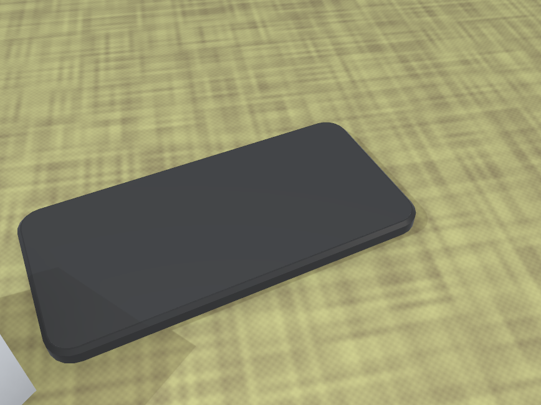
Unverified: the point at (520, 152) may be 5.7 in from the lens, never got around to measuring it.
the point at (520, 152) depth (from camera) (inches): 10.6
